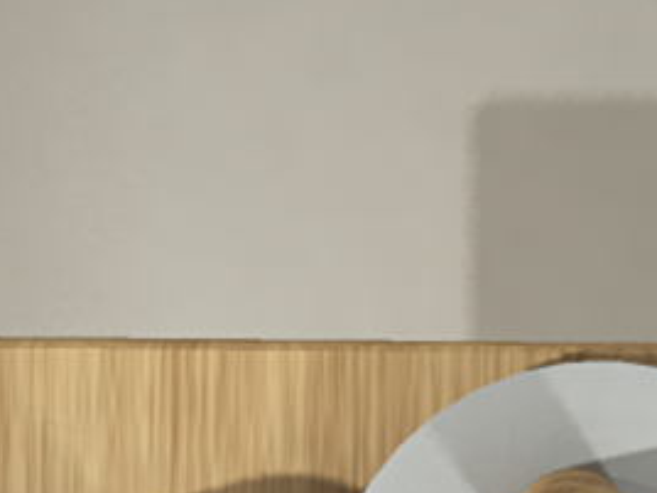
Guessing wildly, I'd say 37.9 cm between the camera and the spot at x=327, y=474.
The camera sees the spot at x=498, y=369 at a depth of 27 cm.
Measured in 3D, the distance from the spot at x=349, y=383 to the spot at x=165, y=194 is 82.1 cm.
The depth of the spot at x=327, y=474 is 27.6 cm.
